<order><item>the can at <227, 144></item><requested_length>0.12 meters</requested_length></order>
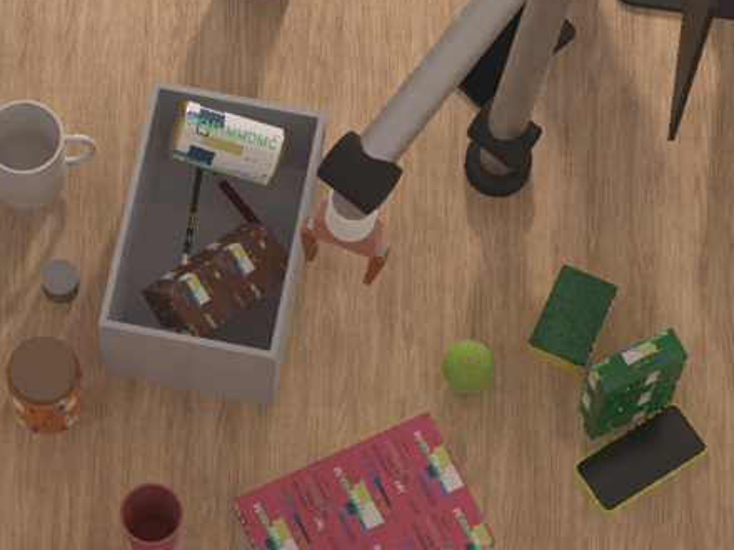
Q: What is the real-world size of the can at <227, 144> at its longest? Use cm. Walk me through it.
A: Distance ≈ 410.7 cm
Edges: (173, 127), (280, 159)
Apparent size = √((280 - 173)² + (159 - 127)²) = 112 px
Focal length ≈ 3660 px
Physical size = distance · apparent size / focal length = 410.7 · 112 / 3660 = 12.6 cm
